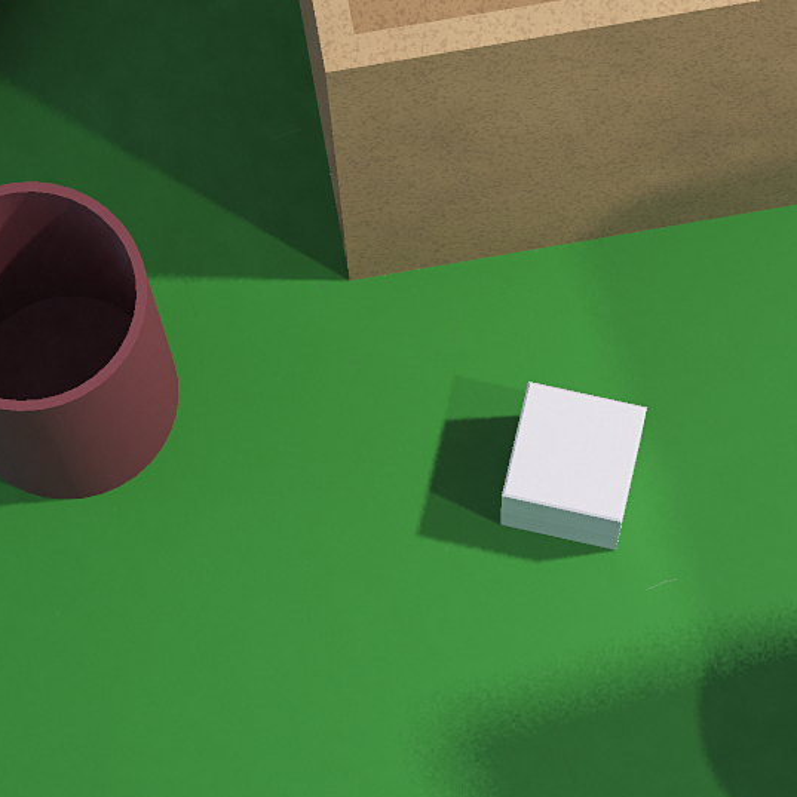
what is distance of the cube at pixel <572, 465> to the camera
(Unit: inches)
36.3

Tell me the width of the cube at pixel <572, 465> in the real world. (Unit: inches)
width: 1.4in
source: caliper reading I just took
1.4

